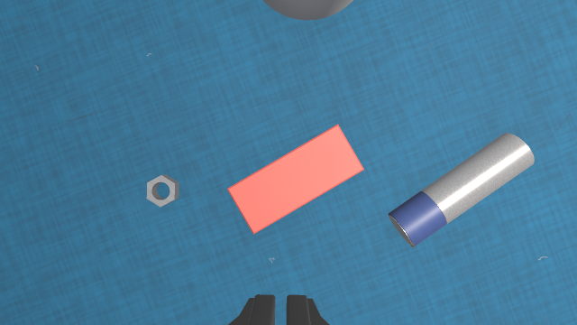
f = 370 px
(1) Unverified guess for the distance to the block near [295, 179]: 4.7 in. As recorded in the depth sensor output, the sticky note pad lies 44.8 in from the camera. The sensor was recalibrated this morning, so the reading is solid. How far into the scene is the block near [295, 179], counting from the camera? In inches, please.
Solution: approximately 6.4 in
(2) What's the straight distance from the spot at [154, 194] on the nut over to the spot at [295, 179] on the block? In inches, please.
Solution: approximately 2.6 in
